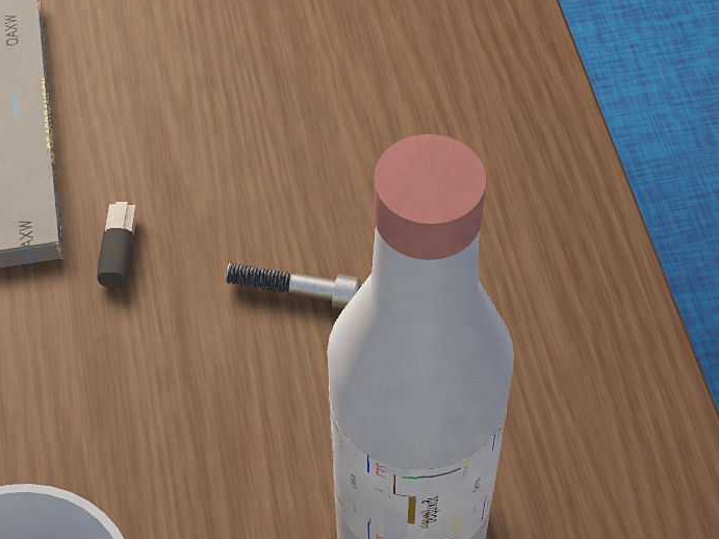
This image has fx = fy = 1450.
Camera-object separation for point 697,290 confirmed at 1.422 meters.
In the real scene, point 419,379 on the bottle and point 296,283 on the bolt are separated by 0.175 meters, point to point.
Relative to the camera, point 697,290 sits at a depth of 1.422 meters.
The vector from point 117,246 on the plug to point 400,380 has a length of 0.207 meters.
